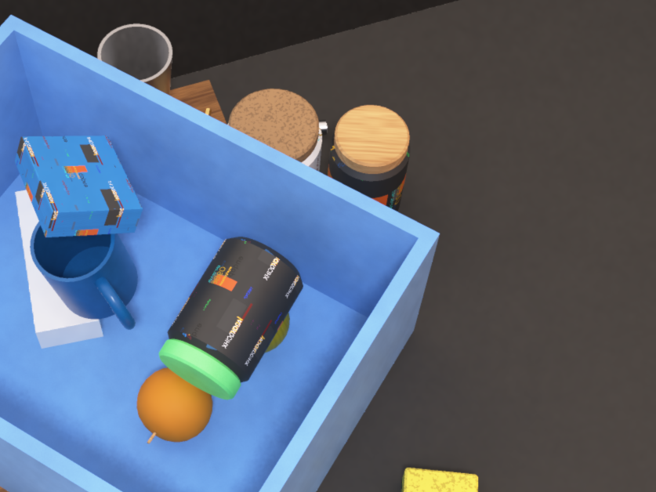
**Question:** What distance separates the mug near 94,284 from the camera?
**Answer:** About 940 millimetres

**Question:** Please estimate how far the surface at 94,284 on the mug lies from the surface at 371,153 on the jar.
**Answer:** About 255 millimetres

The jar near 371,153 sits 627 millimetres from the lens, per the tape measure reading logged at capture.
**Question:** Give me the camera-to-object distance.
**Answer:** 627 millimetres

